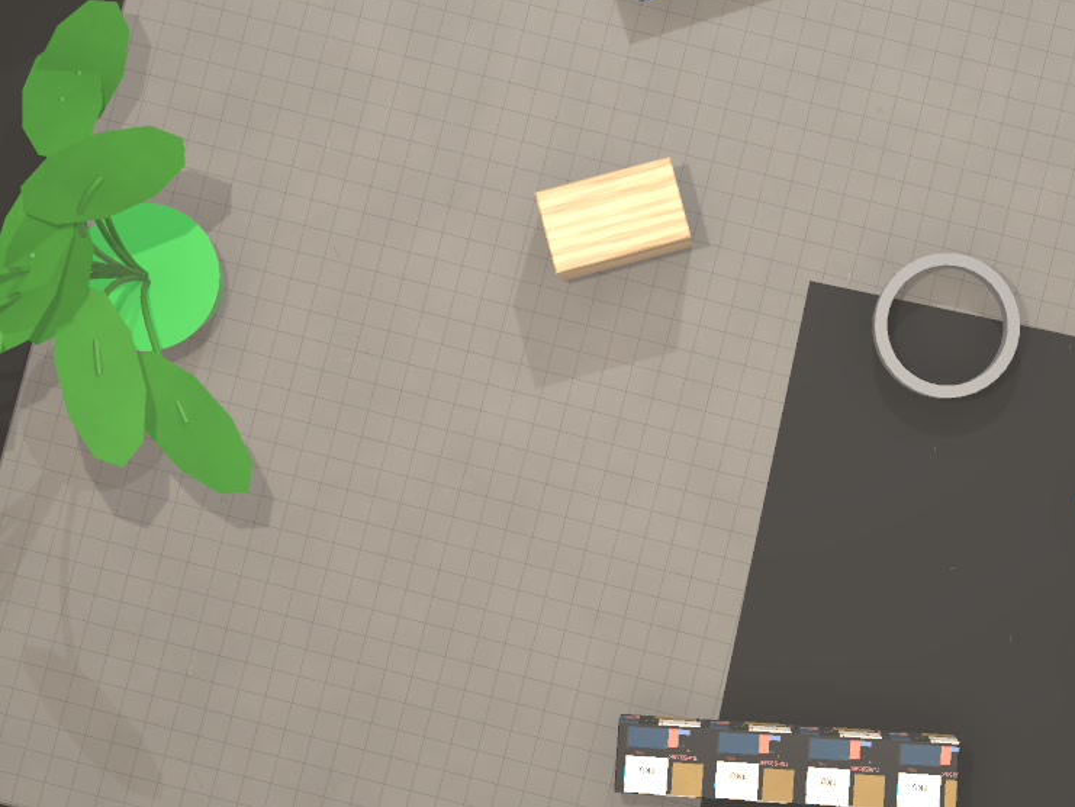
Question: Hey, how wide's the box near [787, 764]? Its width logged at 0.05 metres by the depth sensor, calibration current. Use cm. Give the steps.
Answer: Physical size ≈ 5.0 cm (your figure)
There's nothing to calculate: the width is 5.0 cm.
